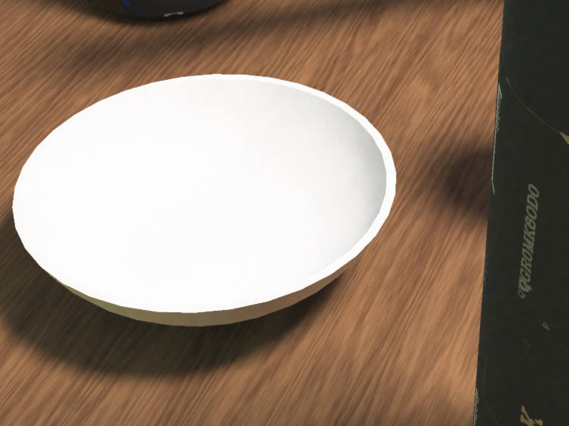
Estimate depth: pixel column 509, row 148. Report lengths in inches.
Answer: 9.8
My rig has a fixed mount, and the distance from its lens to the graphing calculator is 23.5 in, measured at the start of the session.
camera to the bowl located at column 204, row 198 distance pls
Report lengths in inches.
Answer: 17.8
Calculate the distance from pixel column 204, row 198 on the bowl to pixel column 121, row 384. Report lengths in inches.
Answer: 3.5
